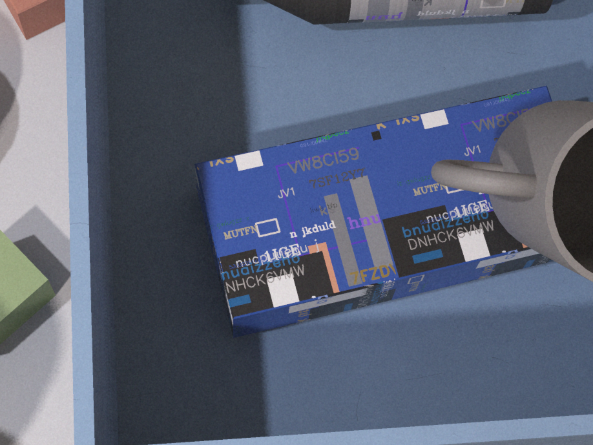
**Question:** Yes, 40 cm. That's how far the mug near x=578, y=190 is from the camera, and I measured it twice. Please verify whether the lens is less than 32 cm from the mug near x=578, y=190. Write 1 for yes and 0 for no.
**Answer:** 0

